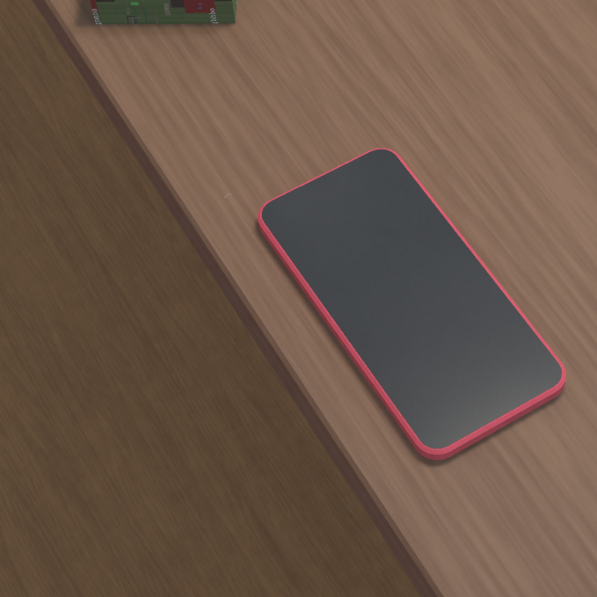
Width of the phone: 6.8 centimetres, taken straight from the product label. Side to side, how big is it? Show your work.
Actual span ≈ 6.8 cm (given)
No estimate is needed, so the answer is 6.8 cm.
